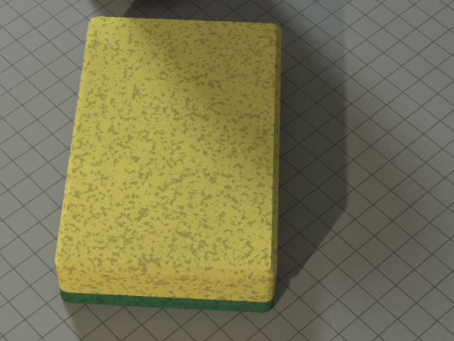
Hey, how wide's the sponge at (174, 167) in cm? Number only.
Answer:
6.9
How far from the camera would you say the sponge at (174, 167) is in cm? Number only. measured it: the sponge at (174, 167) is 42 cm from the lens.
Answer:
42
